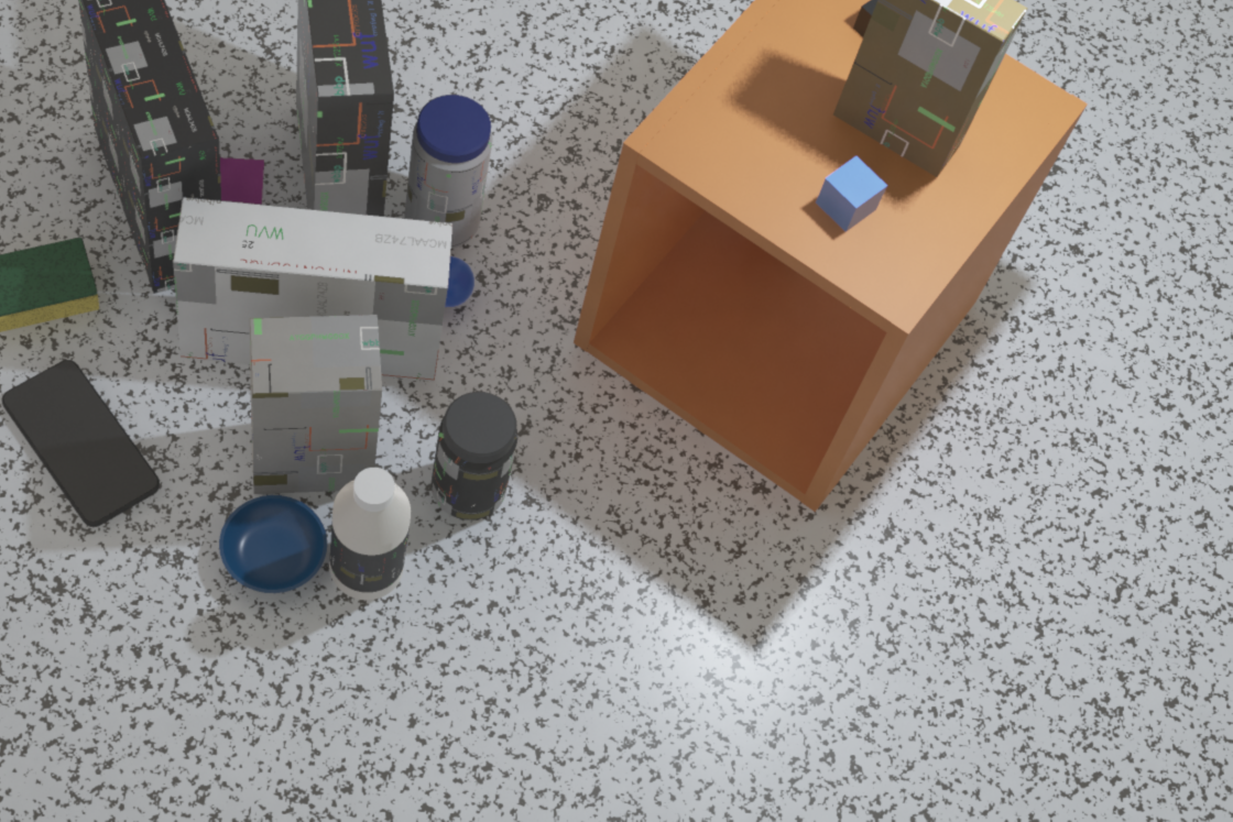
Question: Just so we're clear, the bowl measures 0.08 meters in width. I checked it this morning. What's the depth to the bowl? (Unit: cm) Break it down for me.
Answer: Real size = 8.0 cm (your figure)
Opposite edges: (219, 544), (326, 544)
Size in the image = 326 - 219 = 107 px
Focal length ≈ 2140 px
Depth = focal length · real size / size in the image = 2140 · 8.0 / 107 = 160.0 cm
